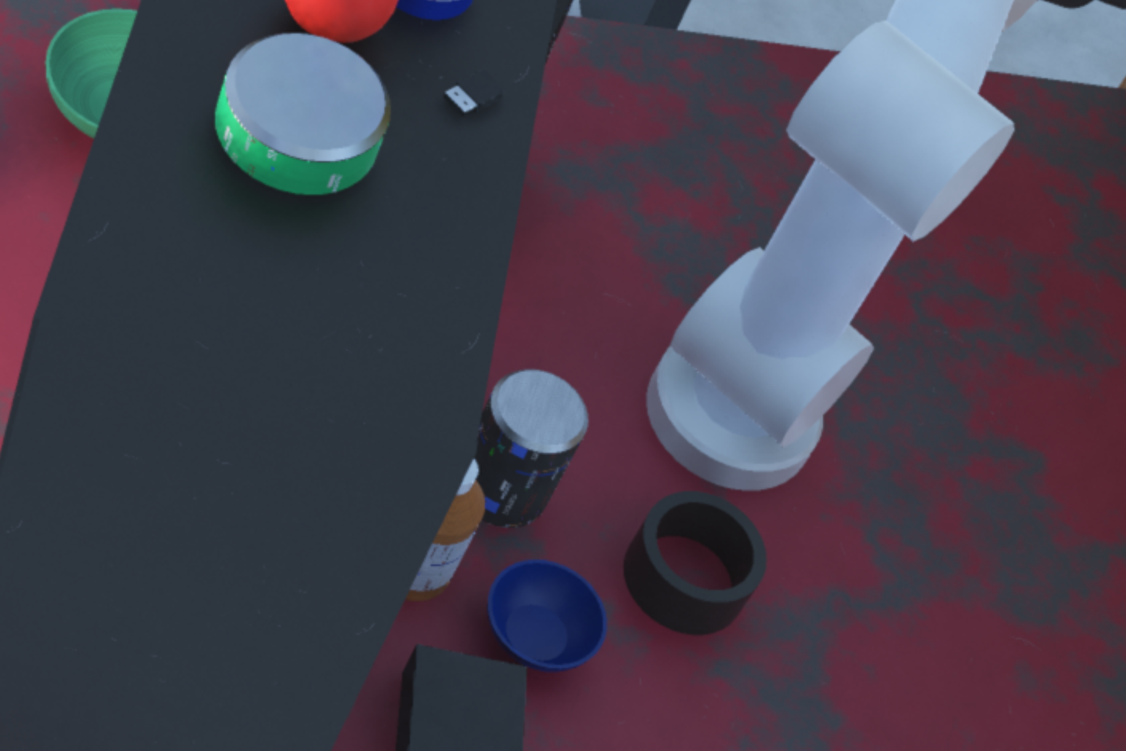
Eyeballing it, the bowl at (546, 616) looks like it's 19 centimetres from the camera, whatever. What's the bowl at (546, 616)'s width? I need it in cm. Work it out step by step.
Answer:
Depth ≈ 190.1 cm
Endpoints: (502, 572), (589, 659)
Size in the image = √((589 - 502)² + (659 - 572)²) = 123 px
Focal length ≈ 2610 px
Real size = depth × size in the image / focal length = 190.1 × 123 / 2610 = 9.0 cm
